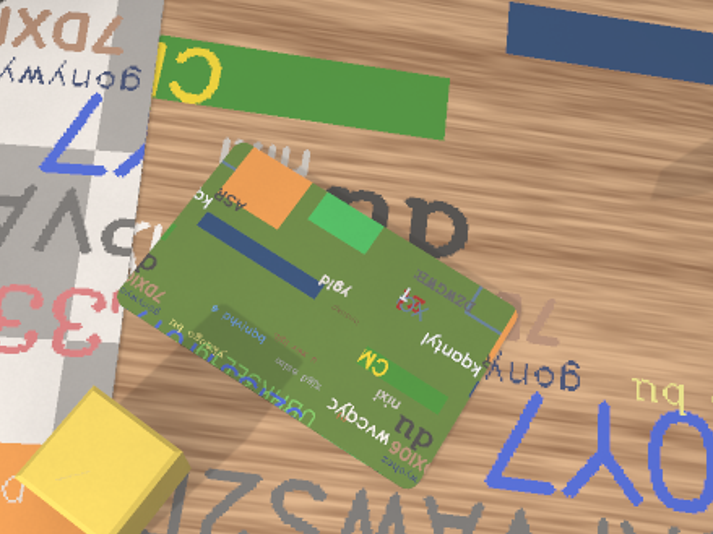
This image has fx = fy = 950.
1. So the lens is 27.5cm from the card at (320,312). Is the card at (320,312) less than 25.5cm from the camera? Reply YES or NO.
NO
